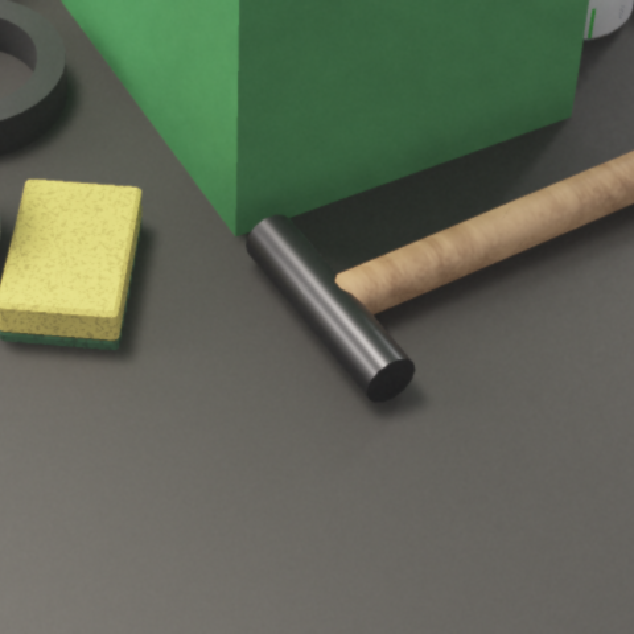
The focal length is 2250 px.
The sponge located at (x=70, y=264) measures 6 centimeters across.
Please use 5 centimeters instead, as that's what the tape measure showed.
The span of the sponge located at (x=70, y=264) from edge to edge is 5 centimeters.
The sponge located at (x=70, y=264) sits 90 centimeters from the camera.
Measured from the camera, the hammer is 91 centimeters away.
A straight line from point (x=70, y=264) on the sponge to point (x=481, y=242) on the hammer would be 17 centimeters long.
